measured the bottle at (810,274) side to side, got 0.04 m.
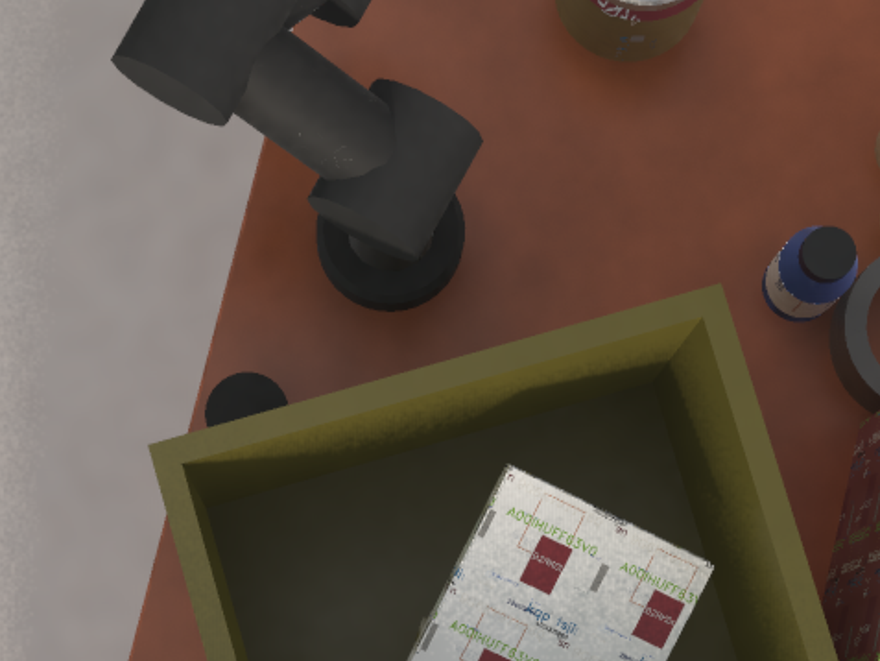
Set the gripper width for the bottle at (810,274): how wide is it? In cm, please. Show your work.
Real span ≈ 4.0 cm (from the question)
Answer: 4.0 cm
